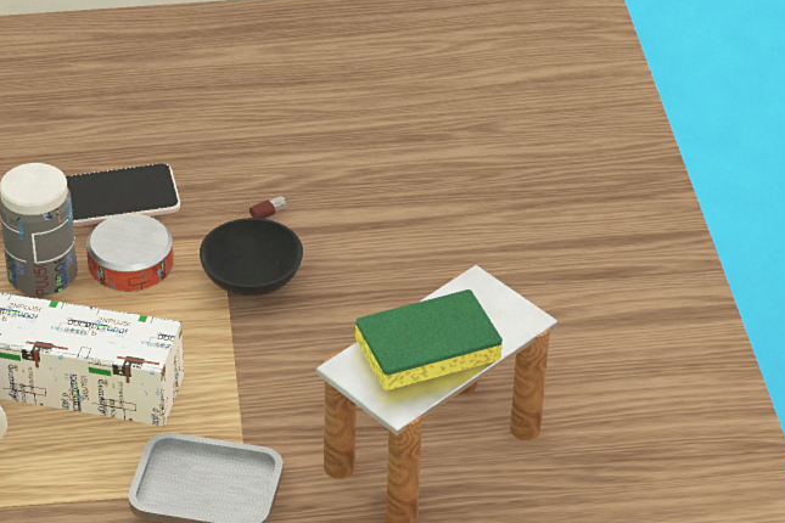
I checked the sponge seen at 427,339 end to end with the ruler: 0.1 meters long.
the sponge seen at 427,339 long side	0.1 meters.
